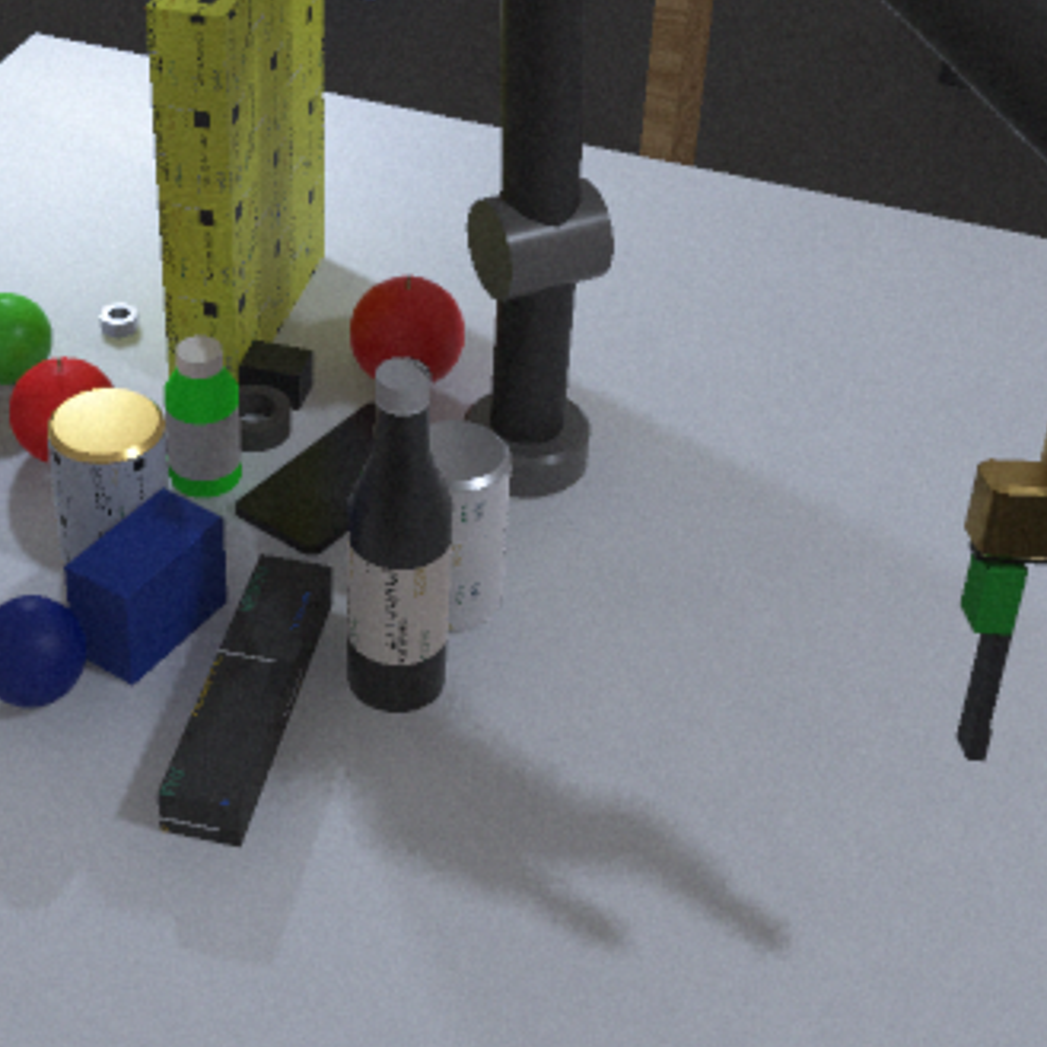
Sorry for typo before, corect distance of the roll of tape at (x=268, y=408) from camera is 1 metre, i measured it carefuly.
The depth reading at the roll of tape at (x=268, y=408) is 1 metre.
